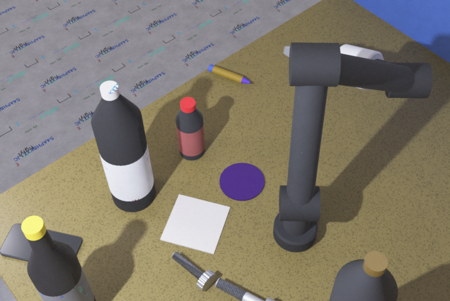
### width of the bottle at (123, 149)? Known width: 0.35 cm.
I think there's been a mix-up: it looks like 8.5 cm, not 0.35 cm.

